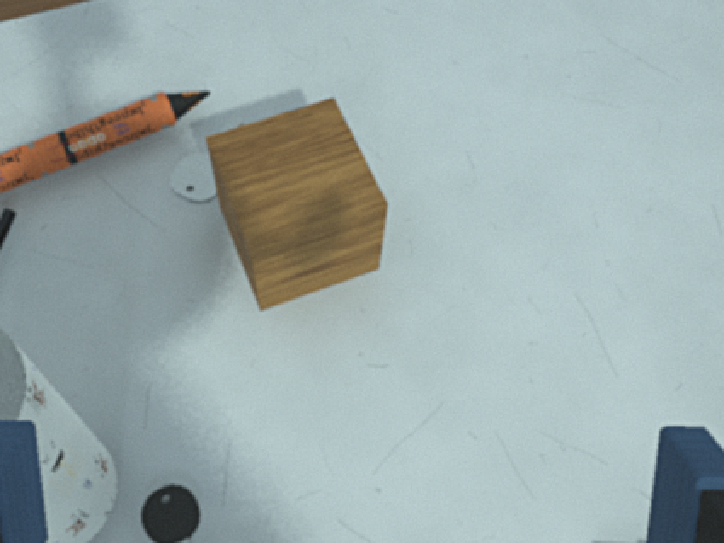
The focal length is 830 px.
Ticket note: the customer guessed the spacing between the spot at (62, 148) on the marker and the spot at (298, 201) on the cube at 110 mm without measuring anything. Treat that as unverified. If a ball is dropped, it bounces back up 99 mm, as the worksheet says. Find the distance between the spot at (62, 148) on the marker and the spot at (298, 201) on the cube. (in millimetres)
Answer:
141 mm
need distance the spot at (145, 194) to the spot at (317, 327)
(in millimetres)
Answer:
114 mm
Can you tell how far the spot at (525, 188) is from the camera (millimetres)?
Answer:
429 mm
